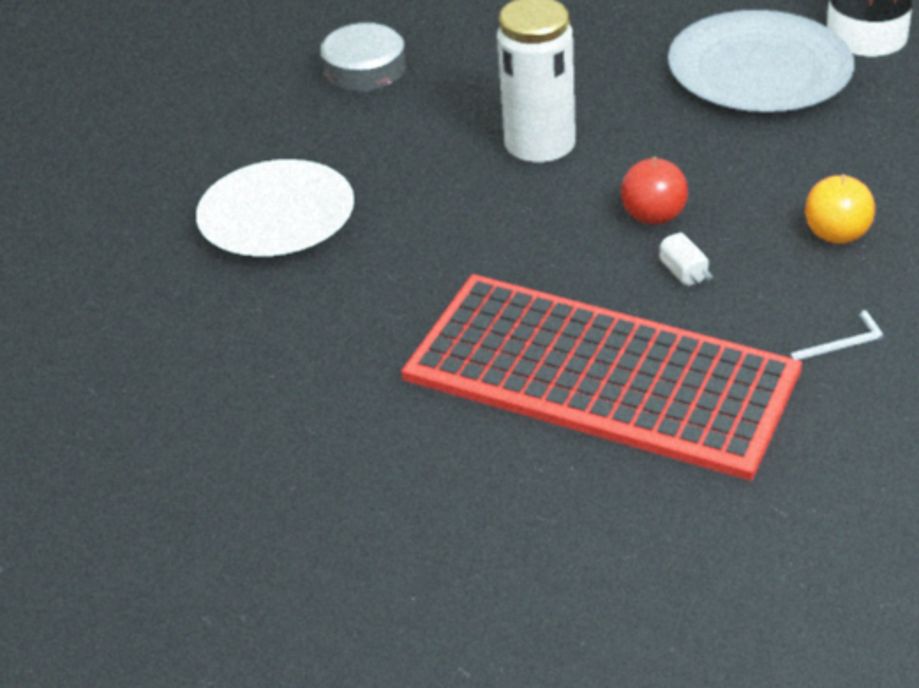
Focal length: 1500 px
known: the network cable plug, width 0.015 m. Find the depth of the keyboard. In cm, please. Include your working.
Actual span ≈ 29.7 cm
Edge pixels: (438, 323), (777, 421)
Span in pixels = √((777 − 438)² + (421 − 323)²) = 353 px
Depth = focal length × actual span ÷ span in pixels = 1500 × 29.7 ÷ 353 = 126.2 cm
